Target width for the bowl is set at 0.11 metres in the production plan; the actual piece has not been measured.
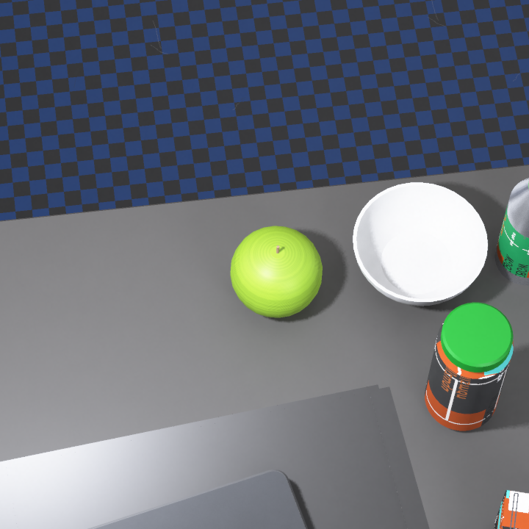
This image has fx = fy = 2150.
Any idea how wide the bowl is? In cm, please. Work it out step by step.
Distance from the camera ≈ 186.6 cm
Edges: (362, 272), (477, 214)
Size in the image = √((477 − 362)² + (272 − 214)²) = 129 px
Actual size = distance from the camera × size in the image ÷ focal length = 186.6 × 129 ÷ 2150 = 11.2 cm
